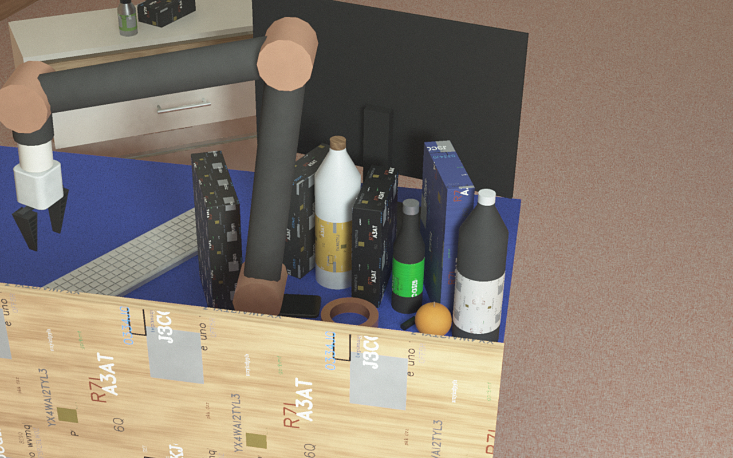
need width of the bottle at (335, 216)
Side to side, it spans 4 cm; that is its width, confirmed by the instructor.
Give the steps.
Actual size = 4.0 cm (given)
No estimate is needed, so the answer is 4.0 cm.
